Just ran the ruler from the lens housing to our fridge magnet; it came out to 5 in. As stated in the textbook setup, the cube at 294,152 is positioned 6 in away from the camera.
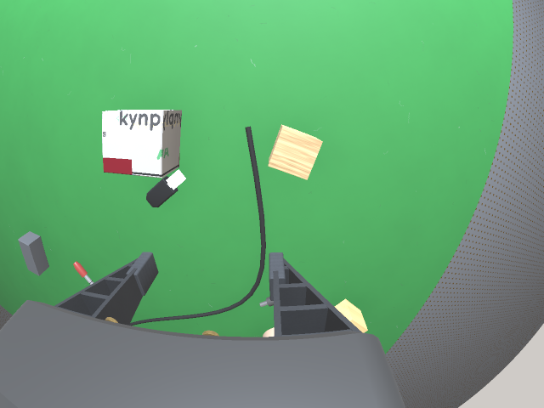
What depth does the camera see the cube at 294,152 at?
6 in
